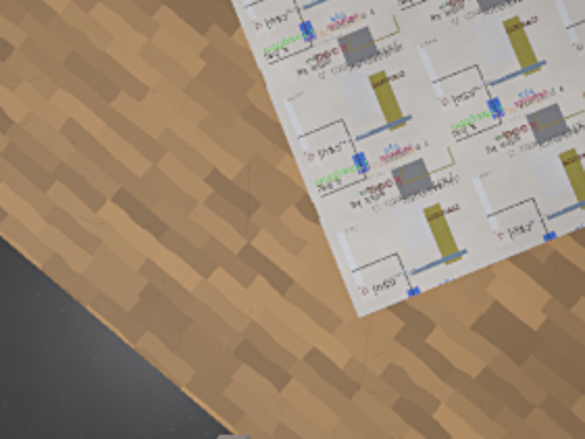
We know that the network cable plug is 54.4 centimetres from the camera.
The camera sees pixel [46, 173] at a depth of 28.1 centimetres.
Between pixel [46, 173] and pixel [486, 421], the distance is 22.8 centimetres.
